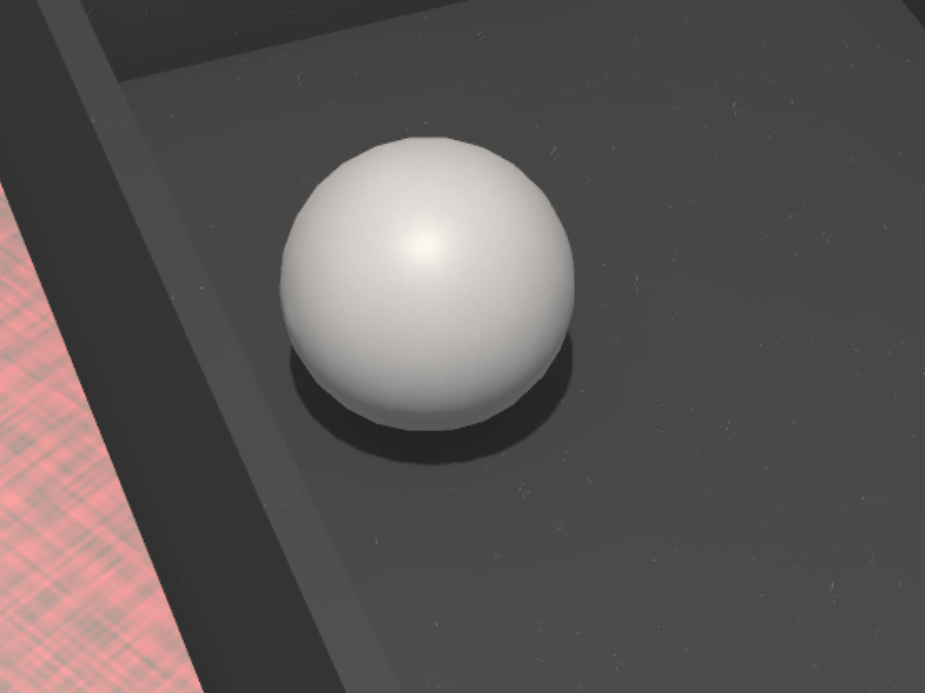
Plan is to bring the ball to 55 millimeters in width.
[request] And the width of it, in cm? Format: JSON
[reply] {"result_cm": 6.5}
